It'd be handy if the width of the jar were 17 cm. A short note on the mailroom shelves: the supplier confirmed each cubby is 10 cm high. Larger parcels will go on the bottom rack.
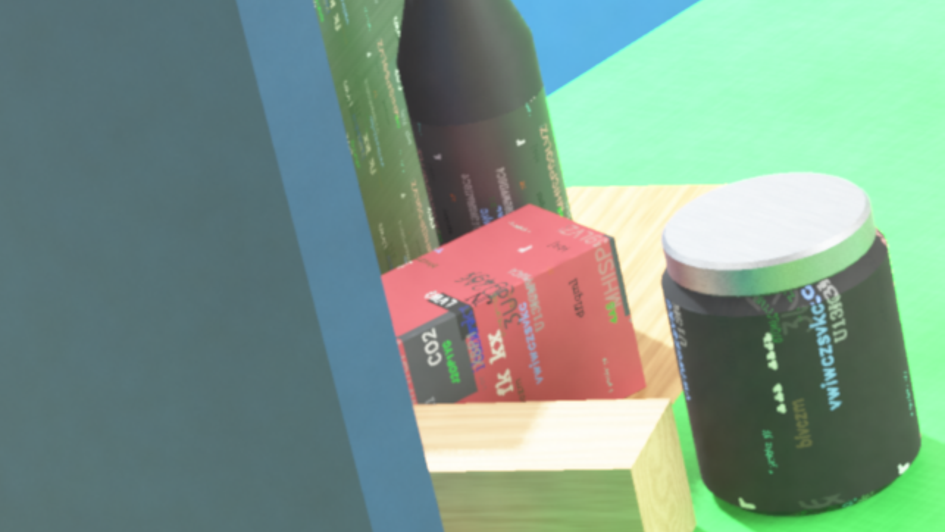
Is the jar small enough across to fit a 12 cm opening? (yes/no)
Yes
